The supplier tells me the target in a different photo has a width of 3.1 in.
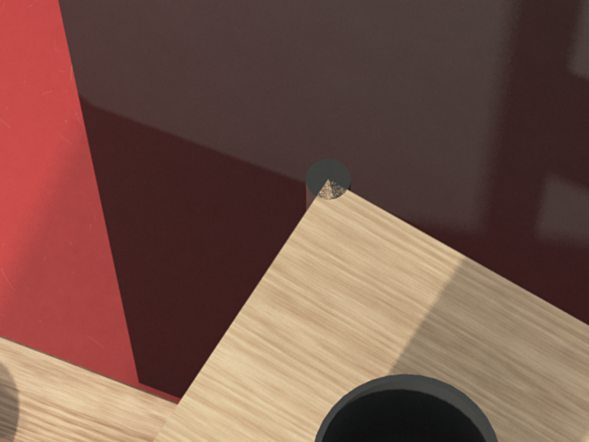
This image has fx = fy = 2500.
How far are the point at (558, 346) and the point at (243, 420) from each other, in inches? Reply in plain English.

Looks like 6 in.

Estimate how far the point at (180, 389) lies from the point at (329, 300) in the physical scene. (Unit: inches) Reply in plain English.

My estimate is 62 in.

